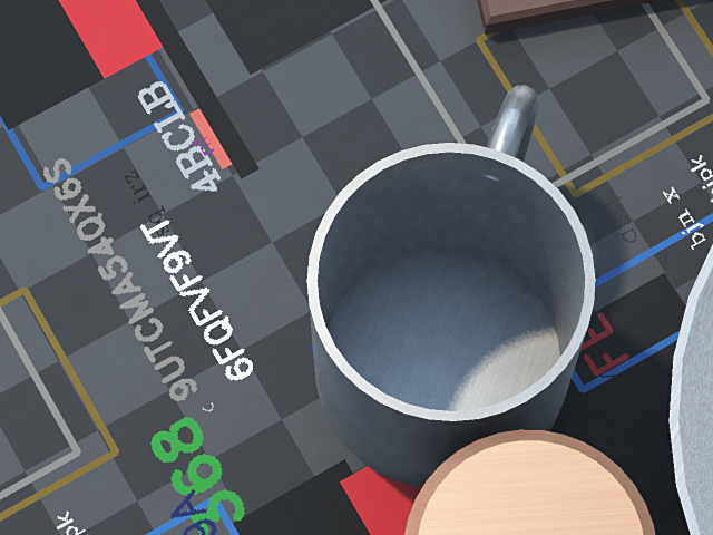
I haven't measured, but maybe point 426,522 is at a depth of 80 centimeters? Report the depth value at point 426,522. Approximately 77 centimeters
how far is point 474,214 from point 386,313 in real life Approximately 6 centimeters
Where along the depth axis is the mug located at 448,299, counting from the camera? Approximately 90 centimeters
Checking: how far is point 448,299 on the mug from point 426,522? Approximately 14 centimeters
